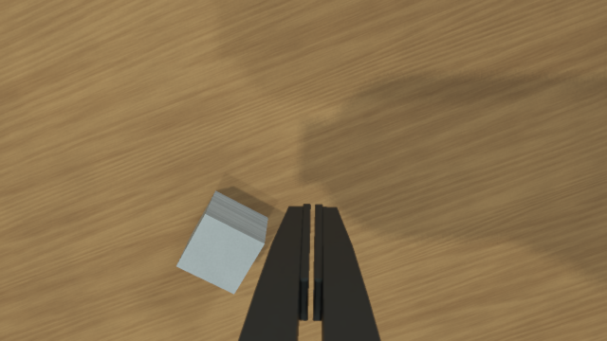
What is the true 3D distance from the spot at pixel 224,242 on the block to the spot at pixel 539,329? 0.157 meters
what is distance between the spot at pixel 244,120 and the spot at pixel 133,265 0.084 meters
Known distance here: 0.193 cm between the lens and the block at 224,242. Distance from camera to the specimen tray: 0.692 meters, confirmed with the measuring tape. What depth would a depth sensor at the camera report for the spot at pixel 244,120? 0.204 meters
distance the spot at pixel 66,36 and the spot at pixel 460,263 0.191 meters
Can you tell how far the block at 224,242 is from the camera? I think there's been a mix-up: it looks like 0.193 meters, not 0.193 cm.
